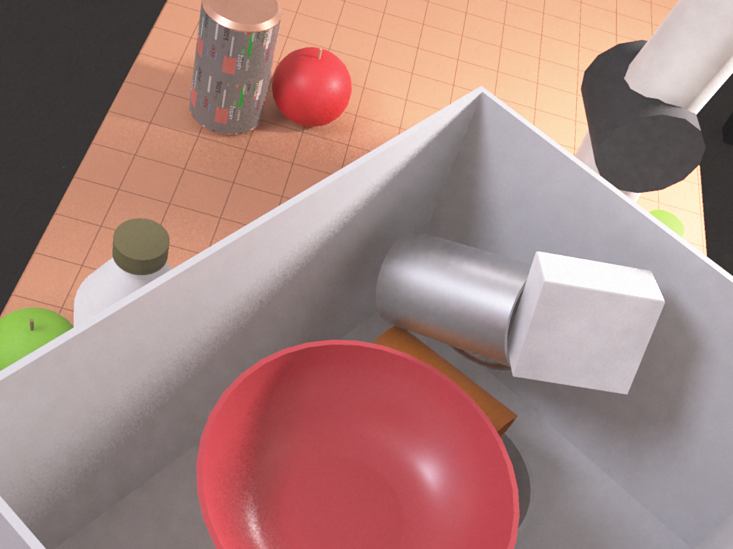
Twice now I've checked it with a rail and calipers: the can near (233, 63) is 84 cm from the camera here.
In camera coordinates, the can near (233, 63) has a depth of 84 cm.
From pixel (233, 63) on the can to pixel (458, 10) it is 36 cm.
